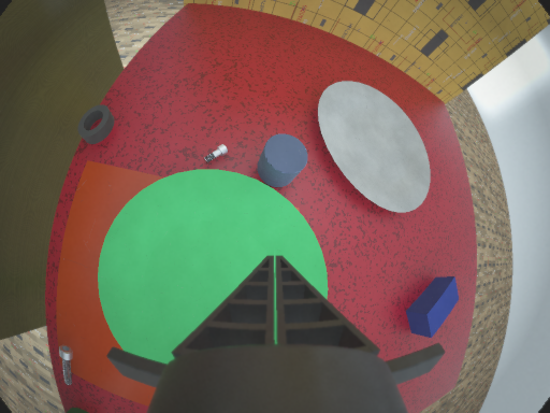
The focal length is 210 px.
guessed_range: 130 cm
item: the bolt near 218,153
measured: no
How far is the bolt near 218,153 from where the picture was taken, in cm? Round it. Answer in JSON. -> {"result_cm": 22}
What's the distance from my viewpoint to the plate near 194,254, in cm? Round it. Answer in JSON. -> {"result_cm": 19}
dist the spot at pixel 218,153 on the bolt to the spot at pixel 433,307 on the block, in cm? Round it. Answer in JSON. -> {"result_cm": 35}
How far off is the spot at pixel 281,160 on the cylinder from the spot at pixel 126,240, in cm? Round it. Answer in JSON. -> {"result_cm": 18}
